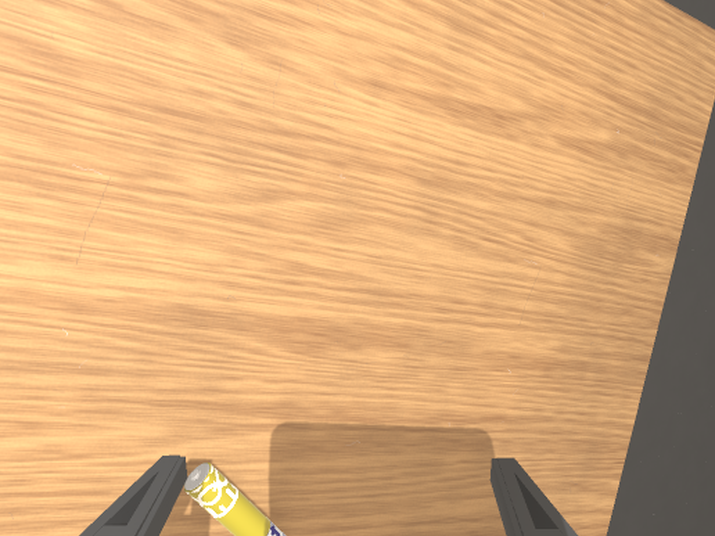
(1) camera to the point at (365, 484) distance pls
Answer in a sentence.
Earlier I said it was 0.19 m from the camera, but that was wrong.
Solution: The point at (365, 484) has a depth from the camera of 0.208 m.
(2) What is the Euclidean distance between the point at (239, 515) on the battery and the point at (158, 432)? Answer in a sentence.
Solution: Measured in 3D, the distance from the point at (239, 515) on the battery to the point at (158, 432) is 0.037 m.
